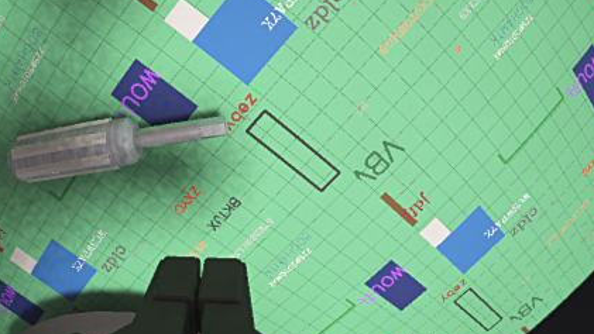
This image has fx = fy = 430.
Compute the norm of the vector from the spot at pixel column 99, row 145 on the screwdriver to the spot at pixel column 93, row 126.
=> around 1 centimetre
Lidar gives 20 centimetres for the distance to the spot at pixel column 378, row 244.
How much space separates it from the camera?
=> 20 centimetres
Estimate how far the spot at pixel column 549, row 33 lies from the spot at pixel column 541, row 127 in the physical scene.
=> around 4.5 centimetres
